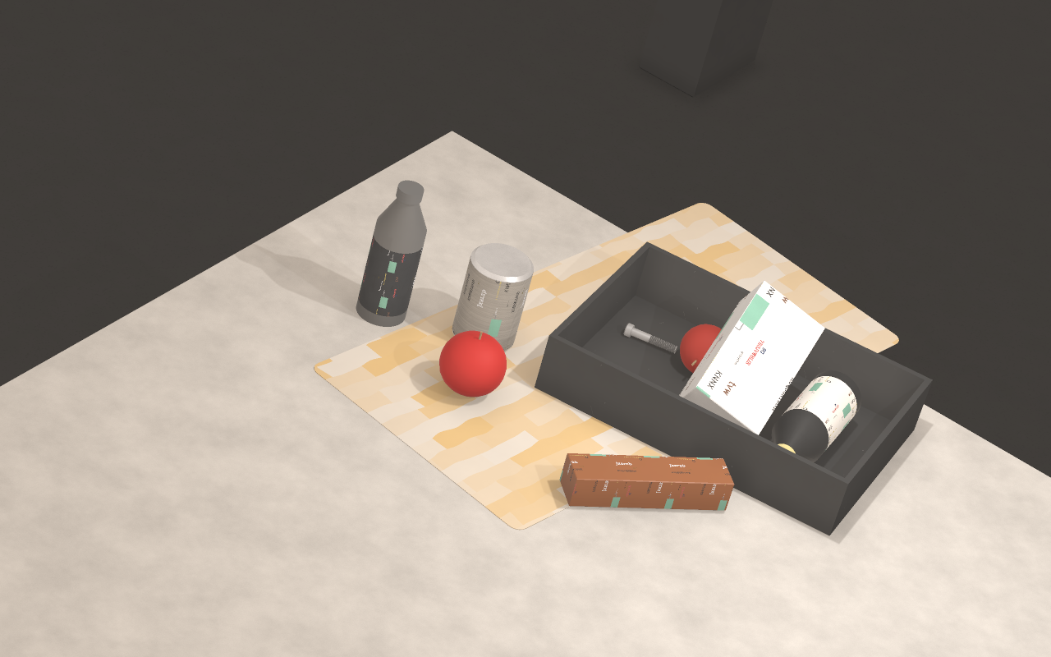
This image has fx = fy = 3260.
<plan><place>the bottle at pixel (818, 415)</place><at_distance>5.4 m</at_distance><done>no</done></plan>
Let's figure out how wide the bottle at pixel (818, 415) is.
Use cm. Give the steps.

Depth ≈ 370.3 cm
Edges: (797, 398), (838, 433)
Apparent span = sqrt((838 - 797)^2 + (433 - 398)^2) = 54 px
Actual span = depth * apparent span / focal length = 370.3 * 54 / 3260 = 6.1 cm
